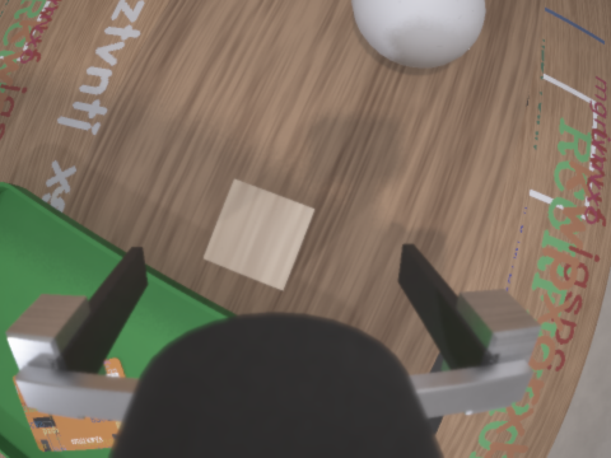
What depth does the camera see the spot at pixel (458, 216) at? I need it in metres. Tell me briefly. 0.204 m, roughly.
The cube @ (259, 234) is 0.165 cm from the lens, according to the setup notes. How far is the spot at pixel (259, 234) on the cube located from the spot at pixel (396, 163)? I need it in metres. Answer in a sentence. The distance is about 0.087 m.
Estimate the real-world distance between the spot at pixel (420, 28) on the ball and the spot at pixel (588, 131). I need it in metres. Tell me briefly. About 0.148 m, straight-line.
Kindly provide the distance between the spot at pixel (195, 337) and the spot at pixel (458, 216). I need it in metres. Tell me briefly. 0.177 m or so.
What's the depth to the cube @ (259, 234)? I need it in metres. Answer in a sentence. I think there's been a mix-up: it looks like 0.165 m, not 0.165 cm.
